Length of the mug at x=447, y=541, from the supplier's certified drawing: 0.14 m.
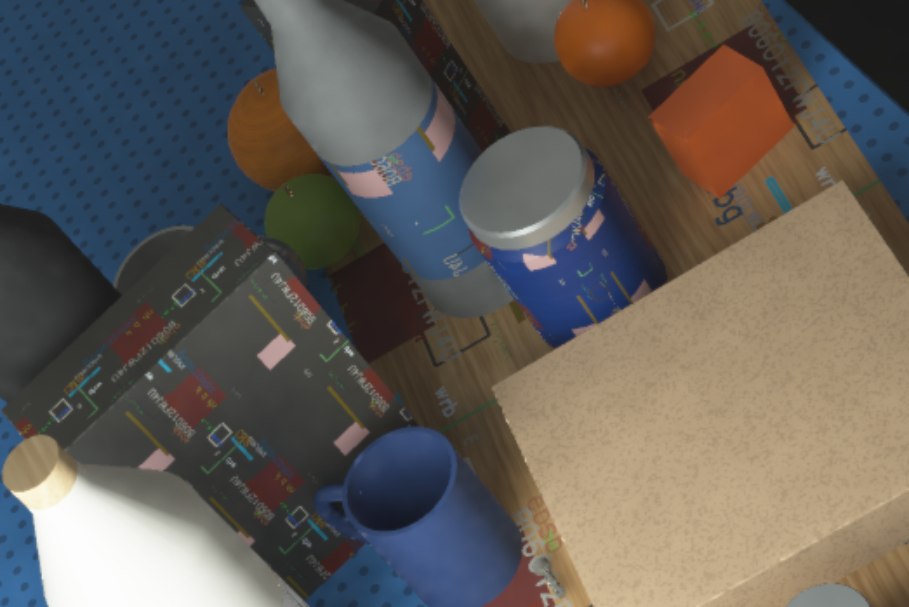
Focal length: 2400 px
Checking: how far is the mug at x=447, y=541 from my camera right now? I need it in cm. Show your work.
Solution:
Actual size ≈ 14.0 cm, as given
Endpoints: (361, 452), (490, 600)
Size in the image = √((490 − 361)² + (600 − 452)²) = 196 px
Depth = focal length × actual size / size in the image = 2400 × 14.0 / 196 = 171.4 cm
